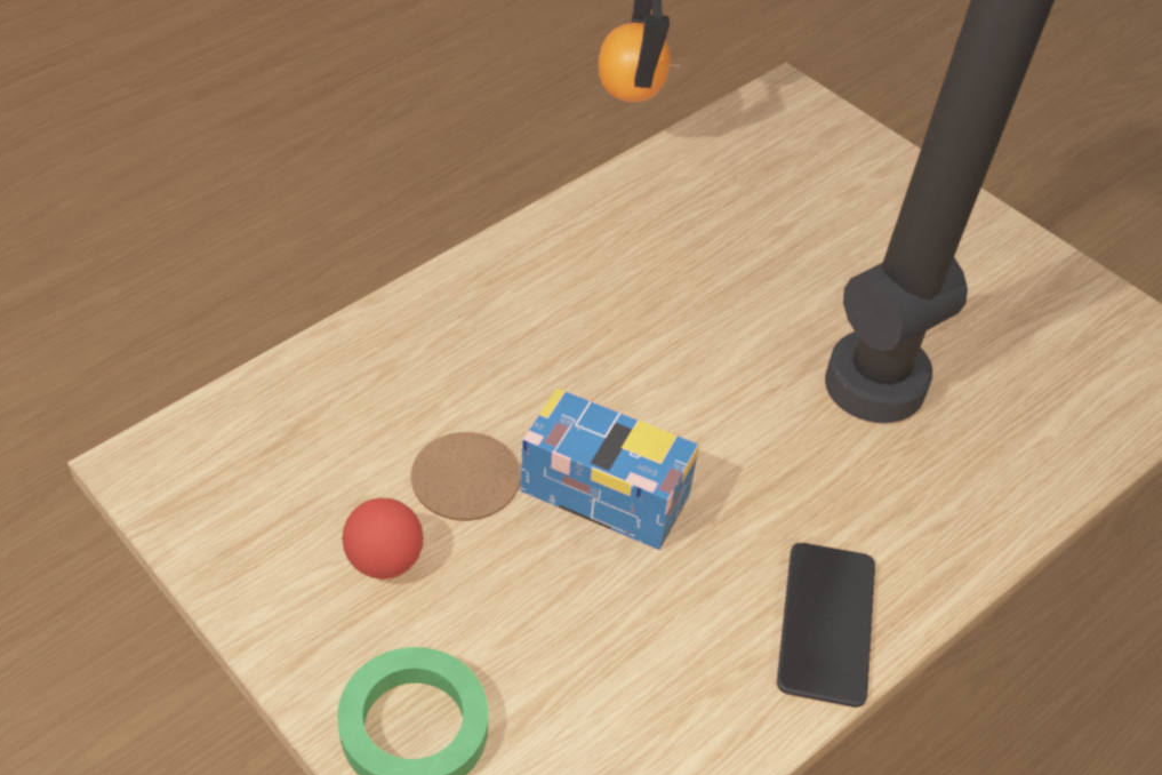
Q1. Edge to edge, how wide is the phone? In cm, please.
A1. 7 cm.

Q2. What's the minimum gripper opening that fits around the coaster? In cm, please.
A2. 9.4 cm.

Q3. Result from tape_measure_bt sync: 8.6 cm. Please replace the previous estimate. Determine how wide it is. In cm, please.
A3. 8.6 cm.

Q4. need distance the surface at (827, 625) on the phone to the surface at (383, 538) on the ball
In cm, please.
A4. 33.2 cm.

